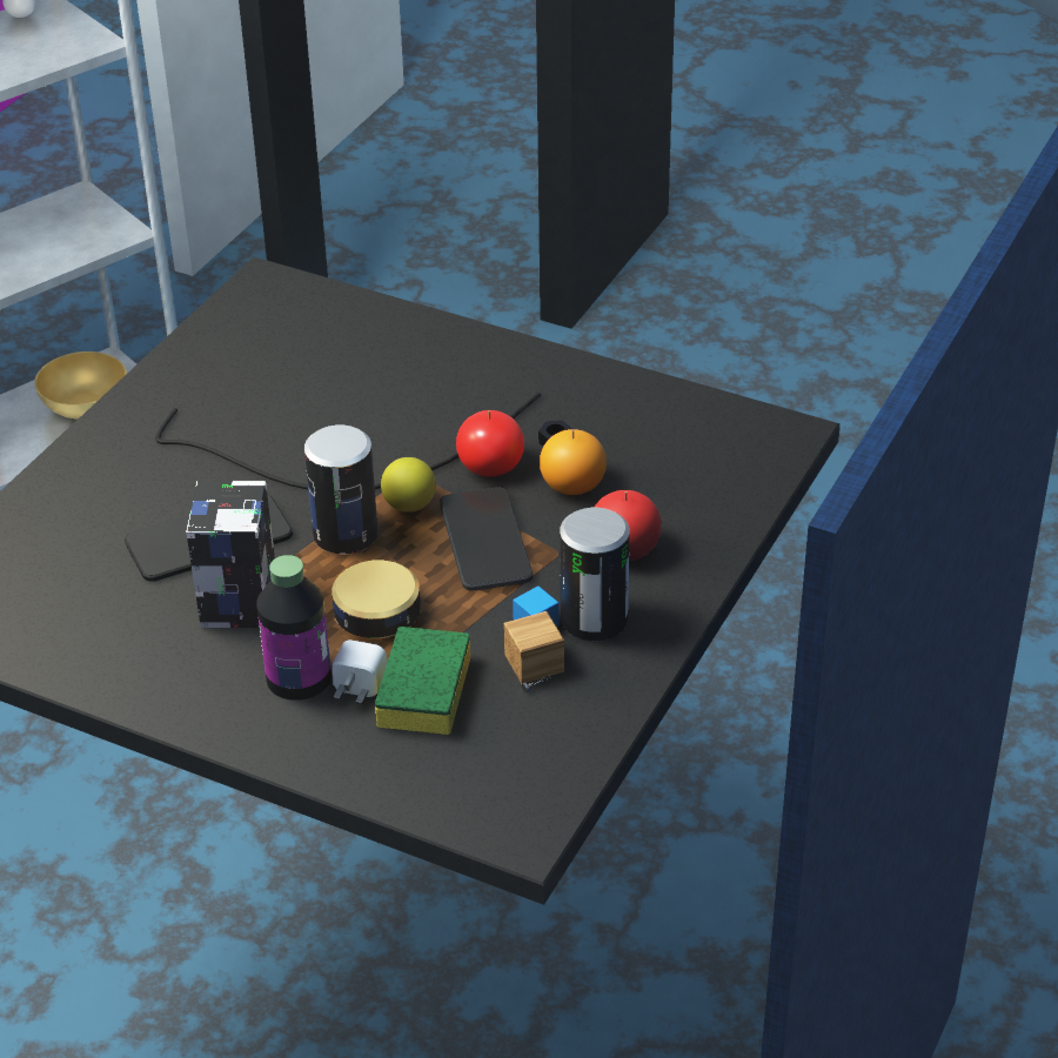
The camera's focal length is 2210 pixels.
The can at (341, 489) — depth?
7.1 ft
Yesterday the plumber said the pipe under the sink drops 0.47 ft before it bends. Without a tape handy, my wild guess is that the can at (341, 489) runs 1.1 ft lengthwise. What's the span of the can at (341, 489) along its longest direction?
0.4 ft
